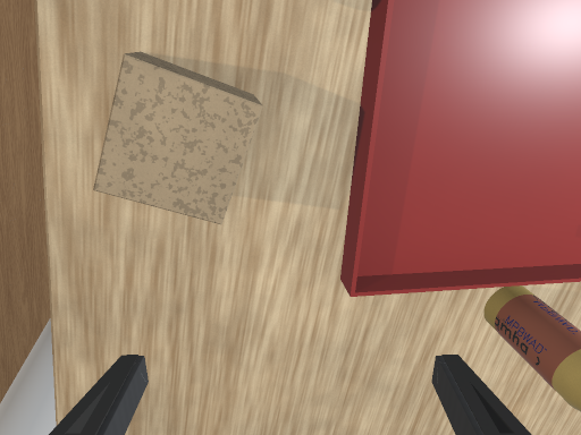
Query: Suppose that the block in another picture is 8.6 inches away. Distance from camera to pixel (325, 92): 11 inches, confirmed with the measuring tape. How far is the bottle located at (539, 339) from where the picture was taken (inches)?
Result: The camera is 12.9 inches from the bottle located at (539, 339).
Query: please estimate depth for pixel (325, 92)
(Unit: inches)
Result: Using the given value, 11 inches.
